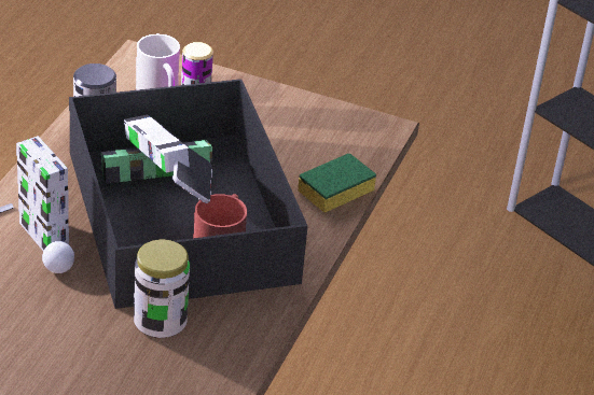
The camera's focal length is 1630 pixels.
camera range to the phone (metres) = 2.58
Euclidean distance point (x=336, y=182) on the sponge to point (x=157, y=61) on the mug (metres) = 0.41
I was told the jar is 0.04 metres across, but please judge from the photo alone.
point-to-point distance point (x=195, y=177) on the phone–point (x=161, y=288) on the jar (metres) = 0.26
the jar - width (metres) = 0.08
